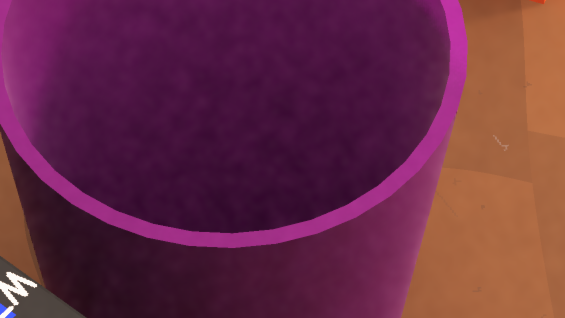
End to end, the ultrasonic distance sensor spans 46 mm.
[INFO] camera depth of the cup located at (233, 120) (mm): 870
